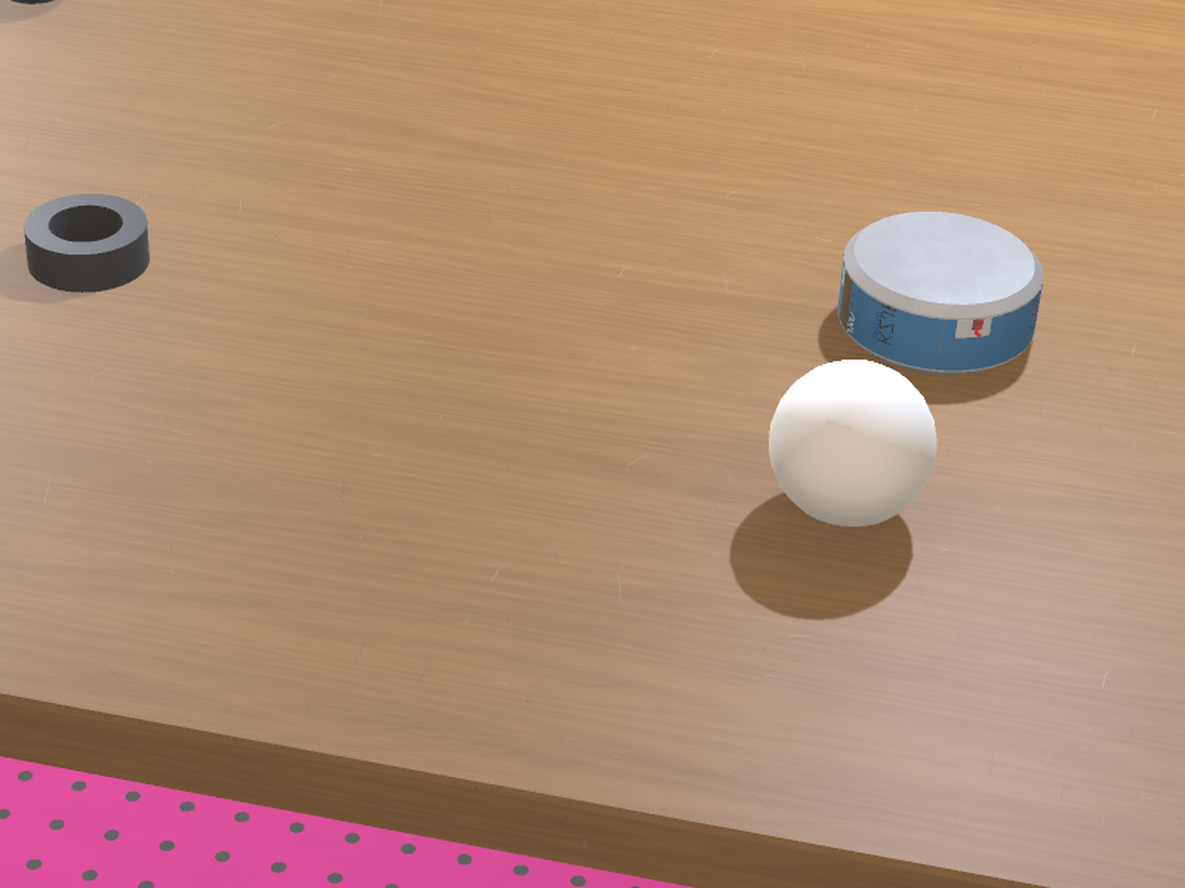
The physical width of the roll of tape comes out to 2.1 inches.
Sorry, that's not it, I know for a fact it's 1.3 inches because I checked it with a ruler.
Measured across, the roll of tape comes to 1.3 inches.
